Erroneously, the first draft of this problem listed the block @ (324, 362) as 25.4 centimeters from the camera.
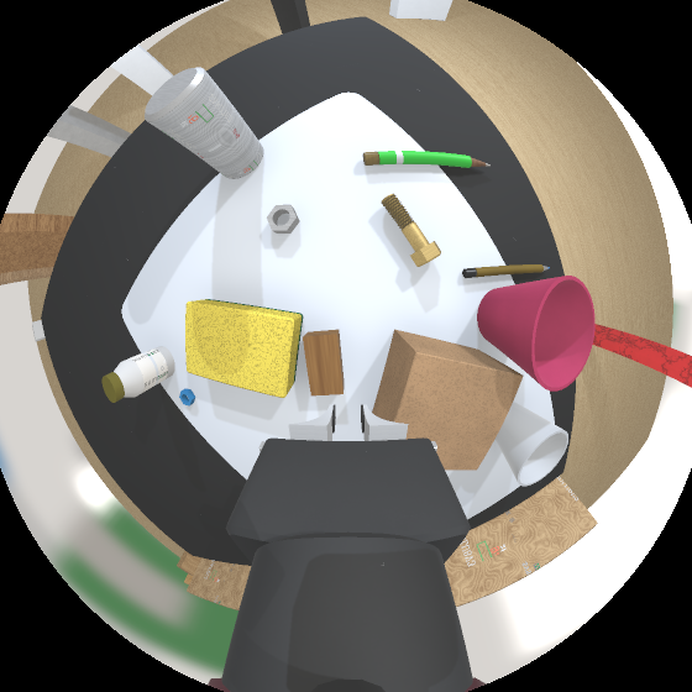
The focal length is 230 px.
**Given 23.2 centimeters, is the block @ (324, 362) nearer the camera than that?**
yep

